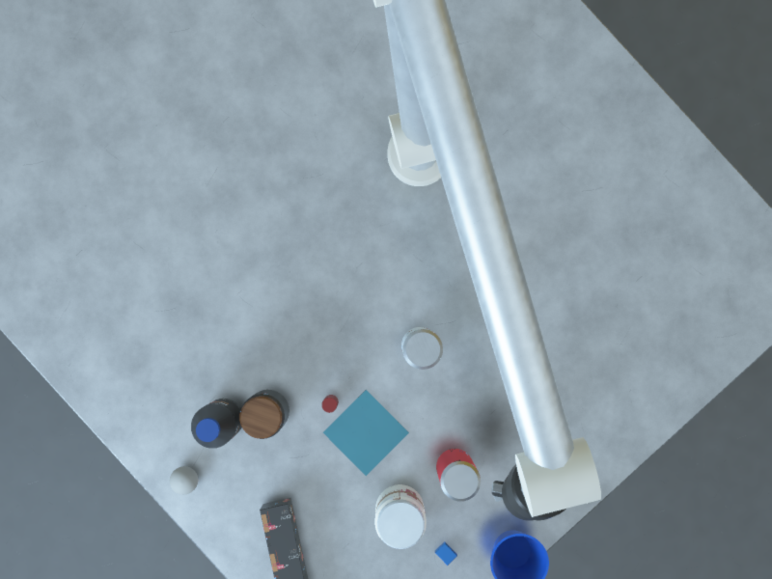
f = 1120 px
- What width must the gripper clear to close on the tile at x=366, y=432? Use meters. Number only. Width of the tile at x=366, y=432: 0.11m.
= 0.11
